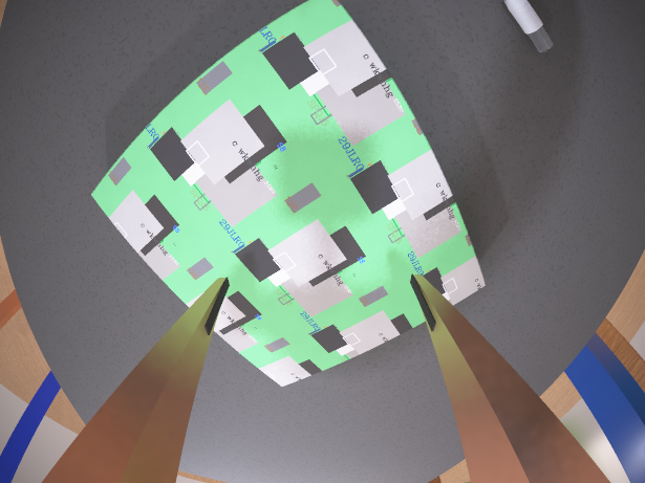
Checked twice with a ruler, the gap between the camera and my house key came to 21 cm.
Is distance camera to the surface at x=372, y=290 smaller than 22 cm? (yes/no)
yes
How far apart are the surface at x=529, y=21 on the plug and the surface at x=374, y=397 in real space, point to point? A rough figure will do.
The distance from the surface at x=529, y=21 on the plug to the surface at x=374, y=397 is 33 cm.
